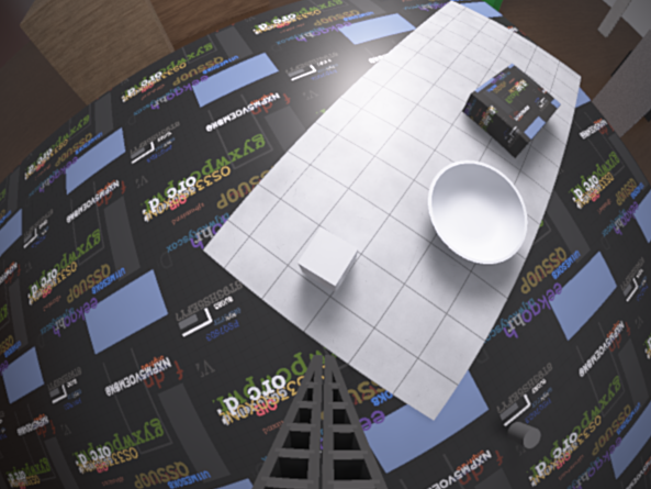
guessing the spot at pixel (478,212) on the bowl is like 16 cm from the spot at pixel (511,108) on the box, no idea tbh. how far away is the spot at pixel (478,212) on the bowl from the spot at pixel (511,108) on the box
14.2 cm
